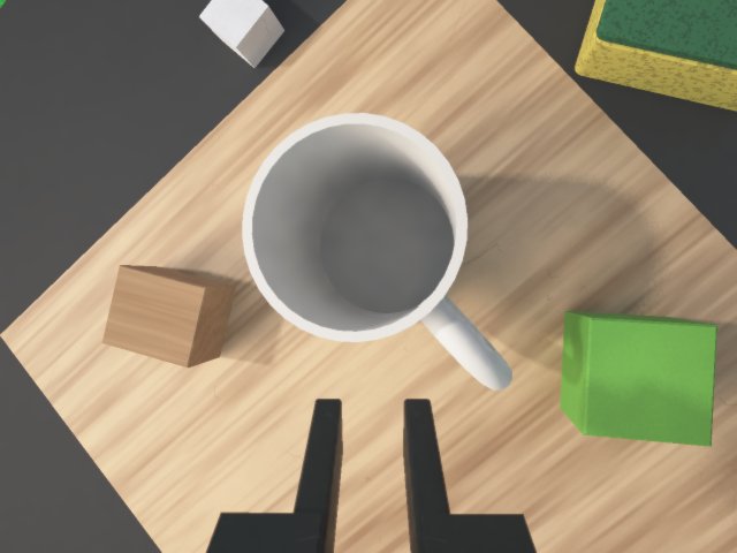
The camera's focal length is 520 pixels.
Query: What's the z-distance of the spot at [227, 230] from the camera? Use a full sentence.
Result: The camera is separated from the spot at [227, 230] by 24.7 centimetres.
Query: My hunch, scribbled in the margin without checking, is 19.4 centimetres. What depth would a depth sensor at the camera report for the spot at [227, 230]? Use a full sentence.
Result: The range from the camera to the spot at [227, 230] is 24.7 centimetres.
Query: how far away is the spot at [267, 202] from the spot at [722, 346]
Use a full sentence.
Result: The direct distance between the spot at [722, 346] and the spot at [267, 202] works out to 19 centimetres.
